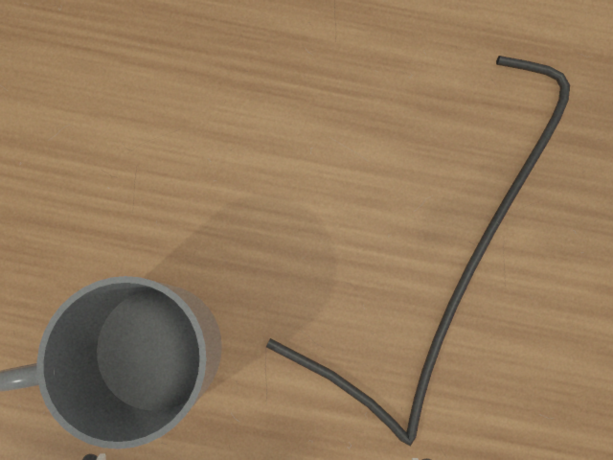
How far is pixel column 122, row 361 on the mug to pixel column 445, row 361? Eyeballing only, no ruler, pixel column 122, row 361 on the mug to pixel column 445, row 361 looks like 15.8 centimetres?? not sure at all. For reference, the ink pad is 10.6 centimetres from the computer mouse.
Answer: approx 19.6 centimetres
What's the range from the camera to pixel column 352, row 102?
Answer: Depth: 34 centimetres.
